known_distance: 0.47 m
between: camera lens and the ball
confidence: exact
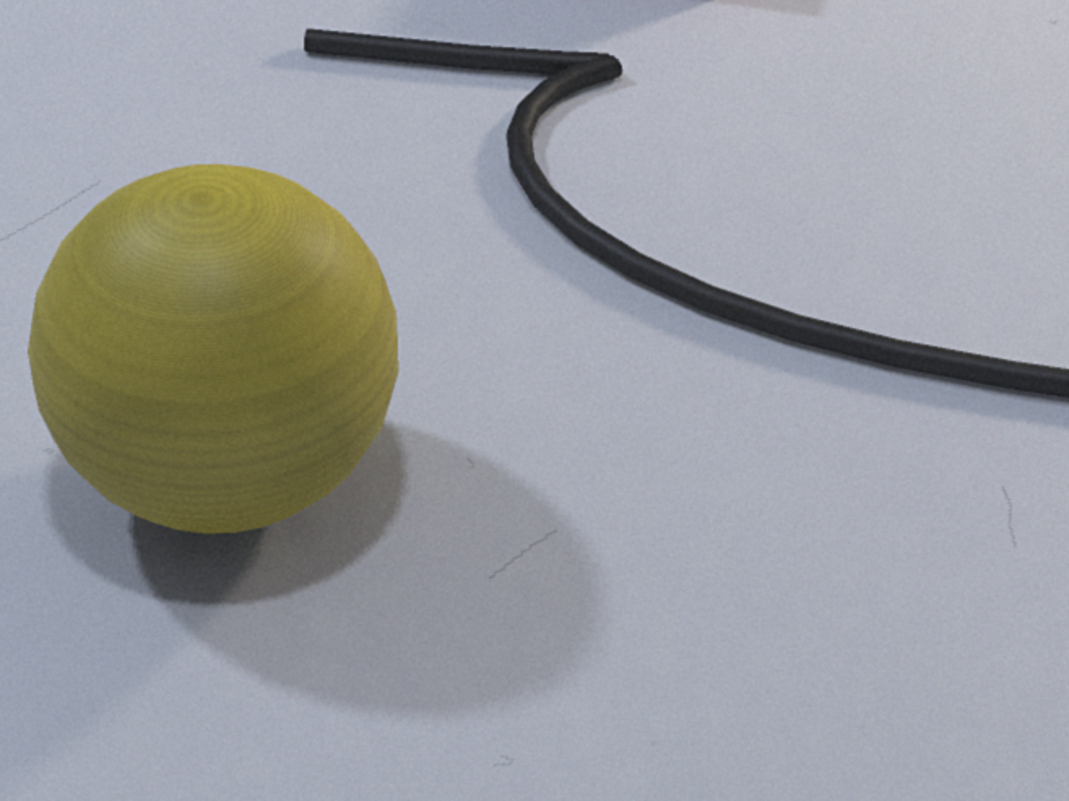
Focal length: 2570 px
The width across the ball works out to 0.07 m.
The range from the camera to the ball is 0.47 m.
